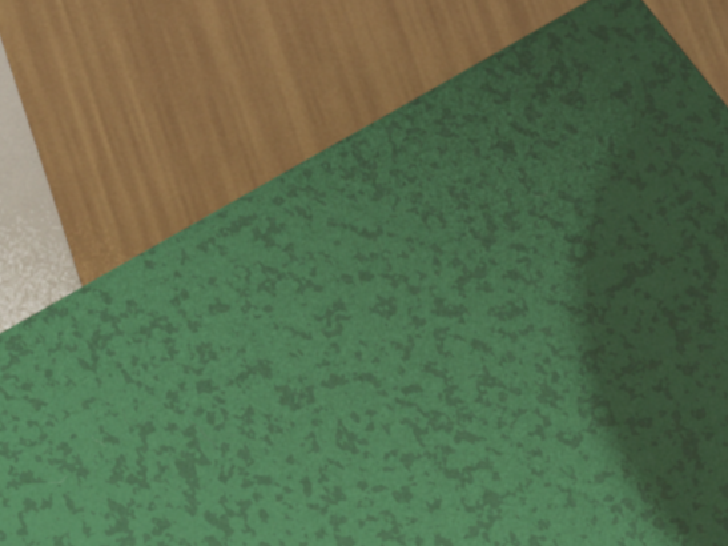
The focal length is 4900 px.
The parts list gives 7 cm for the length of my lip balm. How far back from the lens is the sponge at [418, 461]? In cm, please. 54
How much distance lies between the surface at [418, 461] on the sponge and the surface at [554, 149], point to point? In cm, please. 5
